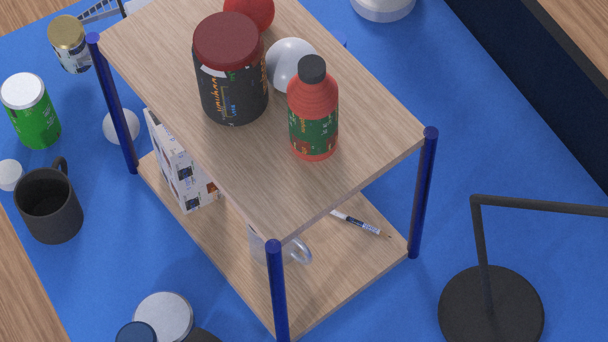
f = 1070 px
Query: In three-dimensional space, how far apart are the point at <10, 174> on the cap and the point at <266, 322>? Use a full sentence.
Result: Measured point to point, the point at <10, 174> on the cap and the point at <266, 322> are 45.6 cm apart.
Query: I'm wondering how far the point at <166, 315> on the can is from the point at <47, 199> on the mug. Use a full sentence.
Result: Taking depth into account, the point at <47, 199> on the mug and the point at <166, 315> on the can are 28.1 cm apart.
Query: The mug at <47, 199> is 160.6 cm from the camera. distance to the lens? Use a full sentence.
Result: Seen from the camera, the mug at <47, 199> lies at a depth of 160.6 cm.
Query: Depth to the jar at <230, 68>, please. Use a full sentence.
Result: The camera is separated from the jar at <230, 68> by 117.1 cm.
